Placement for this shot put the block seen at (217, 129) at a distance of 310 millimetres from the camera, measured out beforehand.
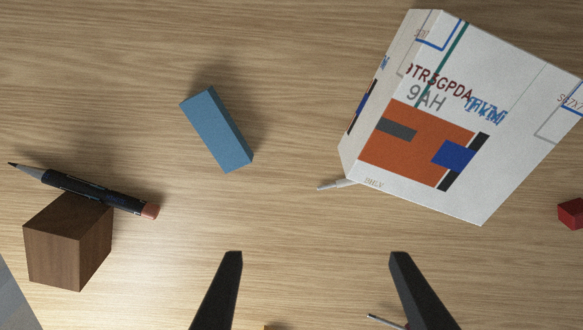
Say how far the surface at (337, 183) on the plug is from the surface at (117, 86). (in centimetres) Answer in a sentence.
It comes to 26.9 centimetres.
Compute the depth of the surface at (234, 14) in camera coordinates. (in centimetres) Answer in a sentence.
That's 27.5 centimetres.
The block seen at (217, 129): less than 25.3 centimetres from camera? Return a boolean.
false
